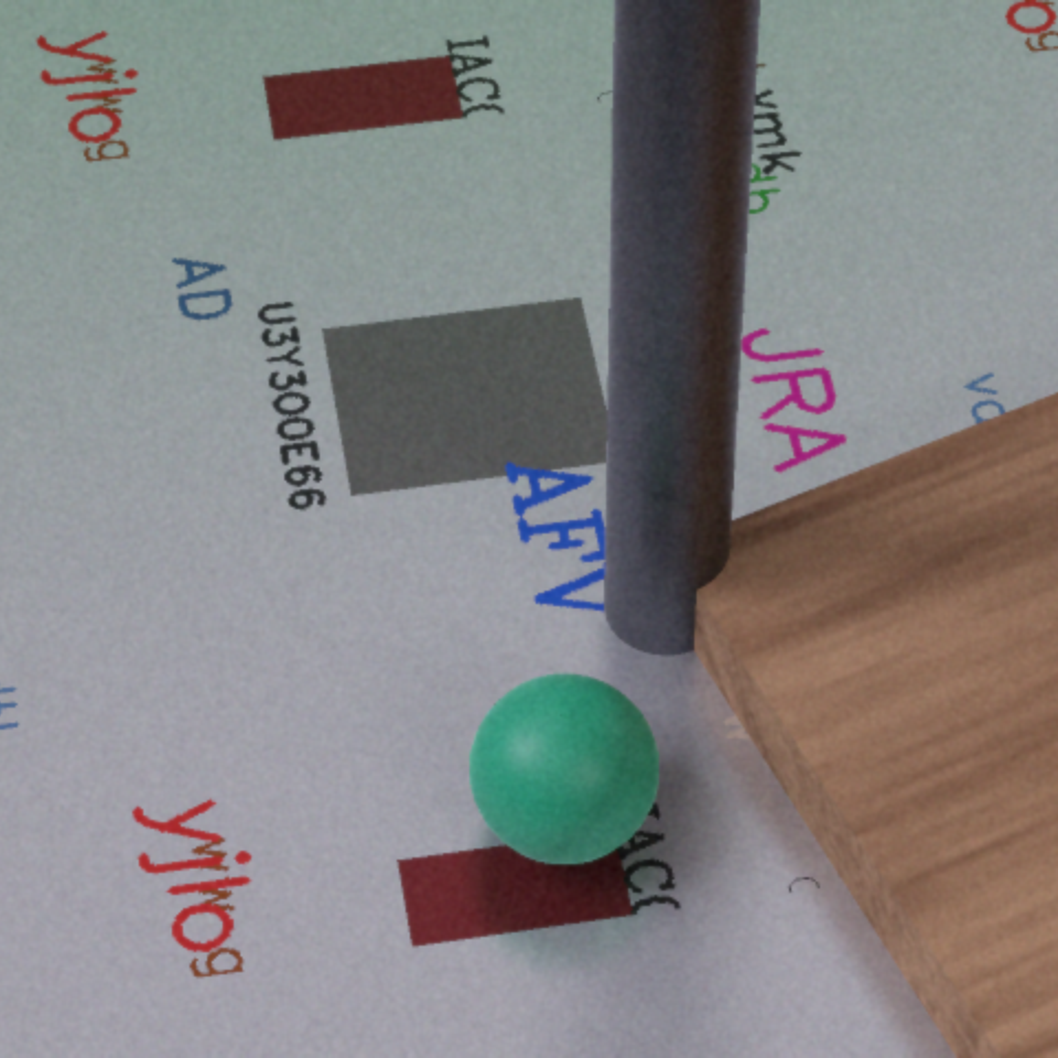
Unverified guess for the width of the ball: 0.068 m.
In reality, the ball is 0.029 m wide.
